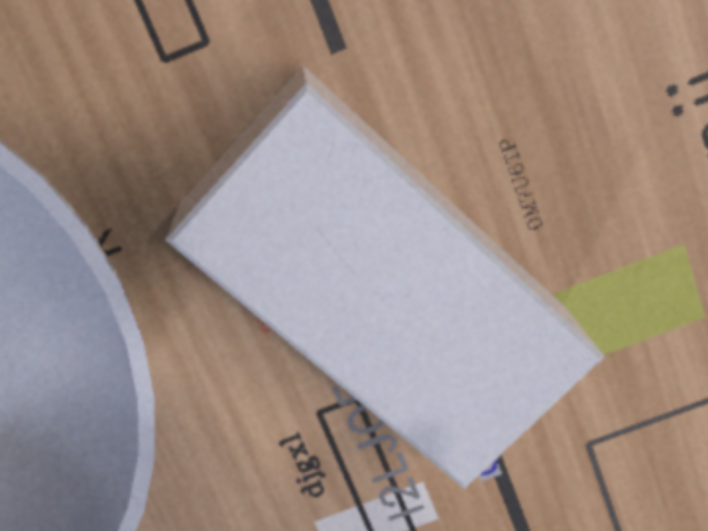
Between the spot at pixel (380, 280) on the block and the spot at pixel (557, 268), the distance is 53 mm.
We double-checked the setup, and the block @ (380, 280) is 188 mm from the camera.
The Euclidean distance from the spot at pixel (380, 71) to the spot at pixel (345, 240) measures 42 mm.
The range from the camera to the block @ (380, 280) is 188 mm.
